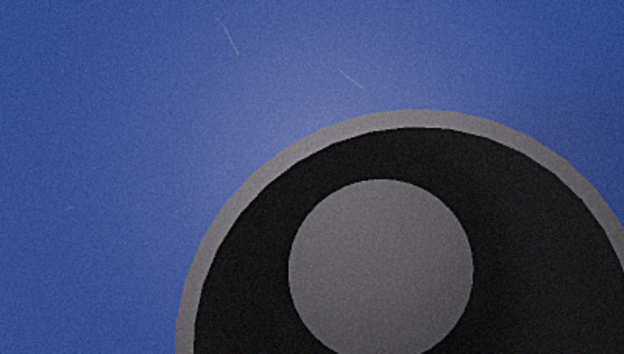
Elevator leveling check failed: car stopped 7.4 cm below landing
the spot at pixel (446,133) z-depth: 17.1 cm
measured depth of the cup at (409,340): 27.3 cm
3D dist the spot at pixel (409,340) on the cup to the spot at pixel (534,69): 8.3 cm
